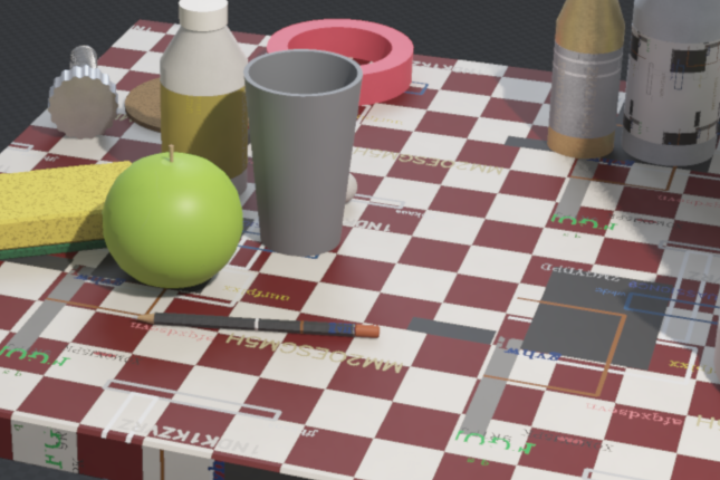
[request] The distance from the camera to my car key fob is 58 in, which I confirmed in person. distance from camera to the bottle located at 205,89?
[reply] 49 in
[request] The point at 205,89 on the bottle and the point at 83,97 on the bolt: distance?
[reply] 5.4 in
